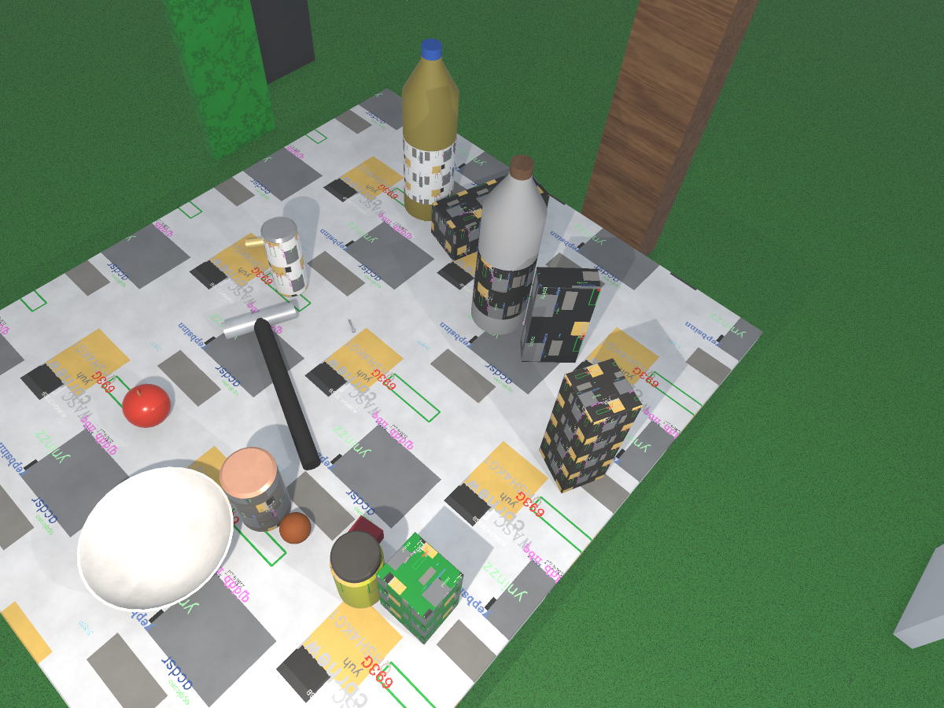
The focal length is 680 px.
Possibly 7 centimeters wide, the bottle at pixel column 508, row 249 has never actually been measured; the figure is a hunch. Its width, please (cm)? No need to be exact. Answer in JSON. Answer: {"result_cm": 8}
